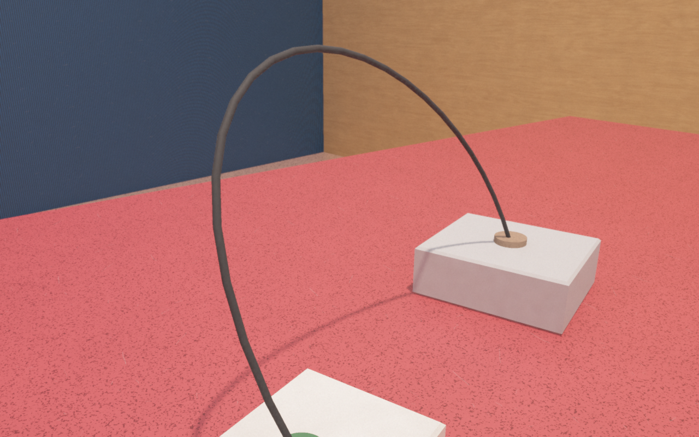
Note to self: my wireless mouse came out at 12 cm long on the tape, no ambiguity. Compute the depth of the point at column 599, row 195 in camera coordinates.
About 73.7 cm.

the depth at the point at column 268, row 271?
About 51.1 cm.

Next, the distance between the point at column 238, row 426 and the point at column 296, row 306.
About 17.5 cm.

